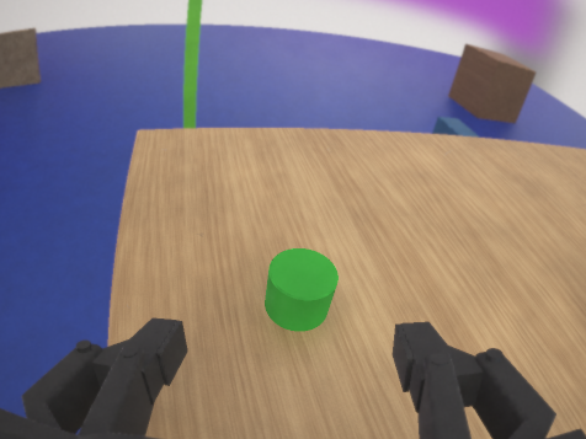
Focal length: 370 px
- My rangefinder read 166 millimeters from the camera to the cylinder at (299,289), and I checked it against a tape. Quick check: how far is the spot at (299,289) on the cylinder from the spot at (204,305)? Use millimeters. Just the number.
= 53
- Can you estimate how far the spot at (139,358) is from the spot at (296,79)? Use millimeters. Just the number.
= 2842
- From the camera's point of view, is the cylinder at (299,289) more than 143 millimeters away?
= Yes
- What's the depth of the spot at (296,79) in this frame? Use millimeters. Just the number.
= 2712
